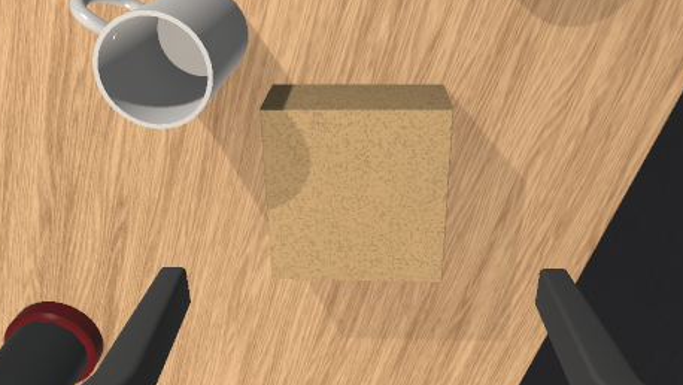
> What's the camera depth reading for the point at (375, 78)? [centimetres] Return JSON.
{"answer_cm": 46.3}
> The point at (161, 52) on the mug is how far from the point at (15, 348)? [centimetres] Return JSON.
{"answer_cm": 29.5}
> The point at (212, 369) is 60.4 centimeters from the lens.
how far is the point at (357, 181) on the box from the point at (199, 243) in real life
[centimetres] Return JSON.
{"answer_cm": 18.2}
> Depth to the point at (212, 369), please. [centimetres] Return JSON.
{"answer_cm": 60.4}
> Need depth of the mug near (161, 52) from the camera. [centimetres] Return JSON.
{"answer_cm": 45.2}
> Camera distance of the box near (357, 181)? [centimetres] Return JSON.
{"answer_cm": 43.6}
